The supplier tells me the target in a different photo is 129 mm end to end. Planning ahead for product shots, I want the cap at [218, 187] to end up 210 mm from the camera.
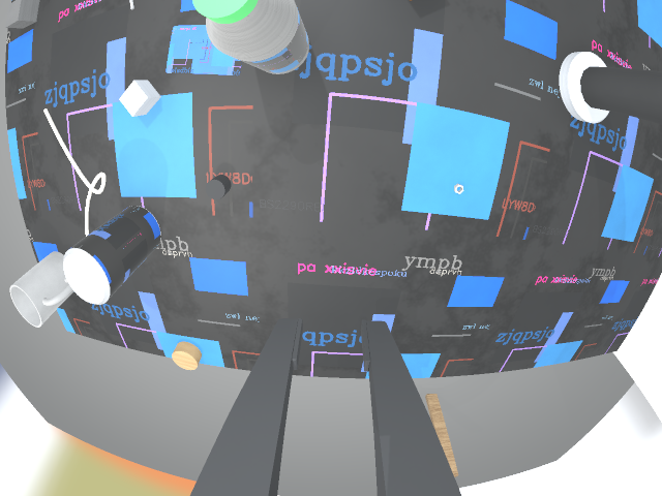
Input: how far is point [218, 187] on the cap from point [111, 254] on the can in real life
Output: roughly 130 mm
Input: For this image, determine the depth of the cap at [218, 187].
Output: roughly 289 mm
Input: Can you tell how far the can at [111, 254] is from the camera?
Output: roughly 239 mm
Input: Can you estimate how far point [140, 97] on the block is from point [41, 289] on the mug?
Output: roughly 315 mm
